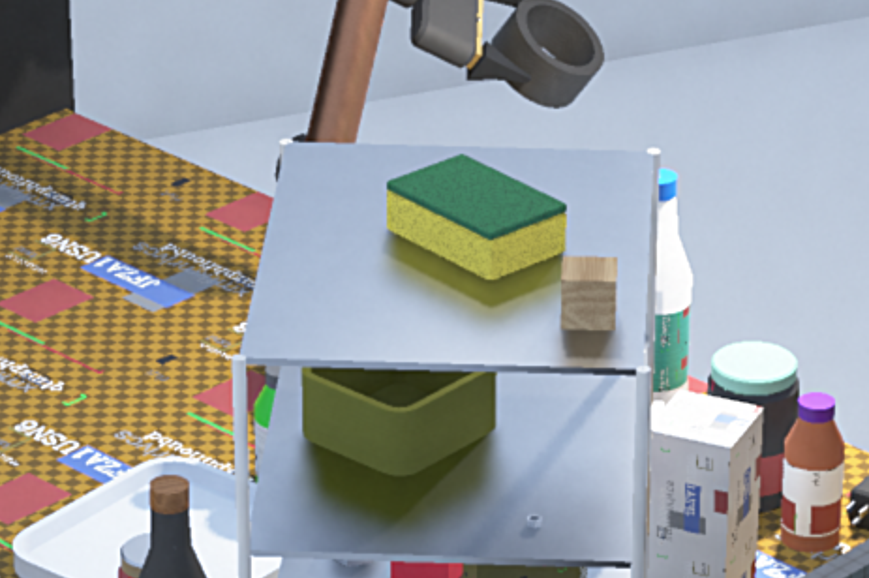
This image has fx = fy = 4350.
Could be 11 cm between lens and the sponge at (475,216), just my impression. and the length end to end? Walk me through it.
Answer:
Depth ~ 305.7 cm
Opposite edges: (395, 178), (554, 255)
Span in the image = sqrt((554 - 395)**2 + (255 - 178)**2) = 177 px
True span = depth * span in the image / focal length = 305.7 * 177 / 4350 = 12.4 cm
